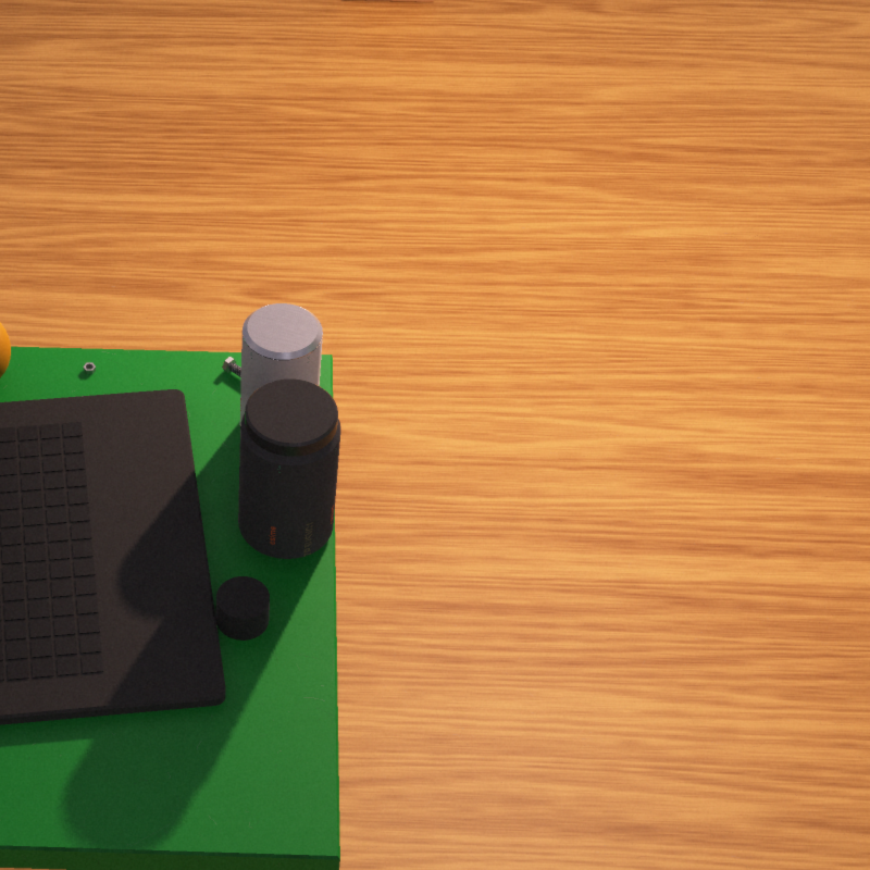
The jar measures 8 cm across.
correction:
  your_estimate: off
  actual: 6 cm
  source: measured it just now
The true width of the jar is 6 cm.
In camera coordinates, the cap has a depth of 117 cm.
